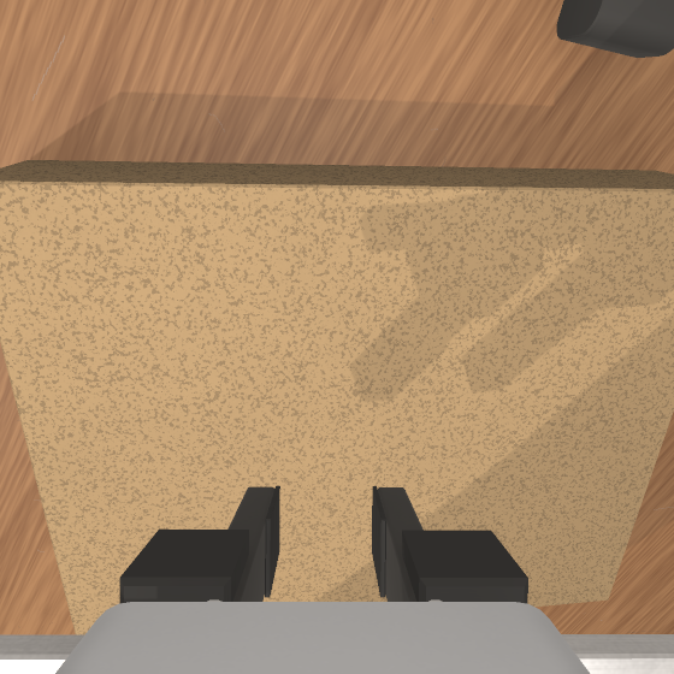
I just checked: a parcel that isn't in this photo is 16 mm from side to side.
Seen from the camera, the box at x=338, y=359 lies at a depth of 185 mm.
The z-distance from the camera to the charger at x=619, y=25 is 173 mm.
